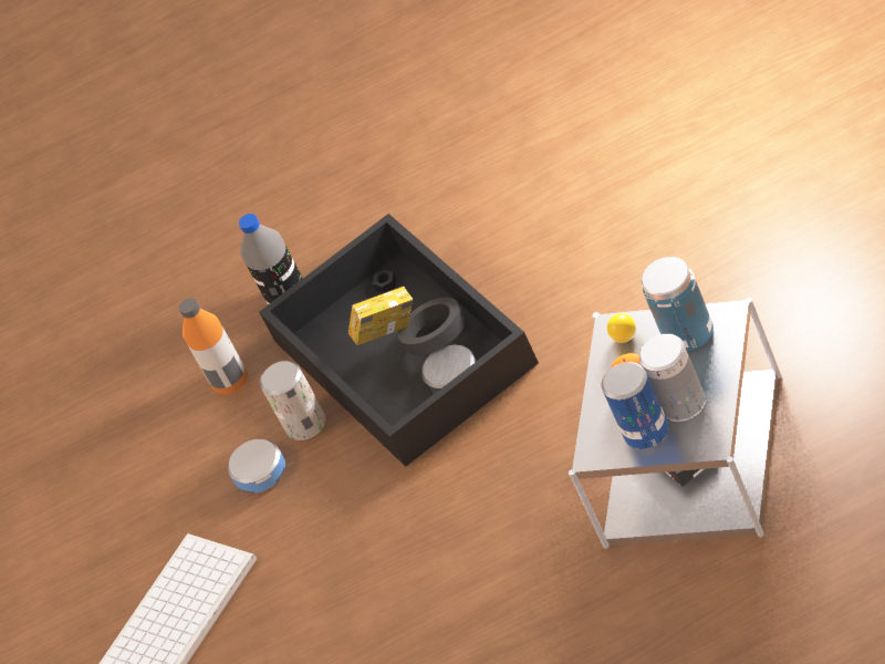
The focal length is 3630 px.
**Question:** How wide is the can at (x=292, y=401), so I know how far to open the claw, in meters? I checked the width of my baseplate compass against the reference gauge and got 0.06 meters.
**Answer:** Approx. 0.06 meters.

